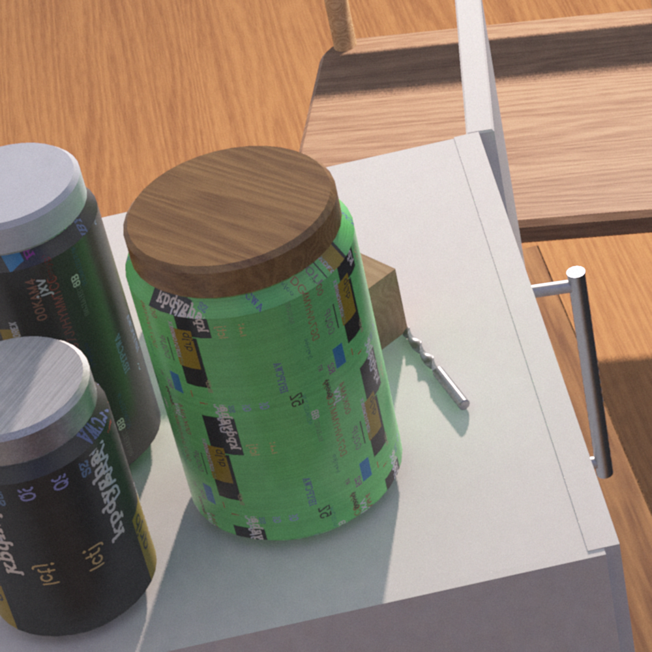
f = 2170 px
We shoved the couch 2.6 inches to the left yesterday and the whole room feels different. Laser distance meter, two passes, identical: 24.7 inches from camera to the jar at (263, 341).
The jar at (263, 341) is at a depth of 24.7 inches.
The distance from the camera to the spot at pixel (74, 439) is 24.7 inches.
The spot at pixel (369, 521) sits 26.8 inches from the camera.
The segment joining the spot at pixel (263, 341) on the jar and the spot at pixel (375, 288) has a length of 4.5 inches.
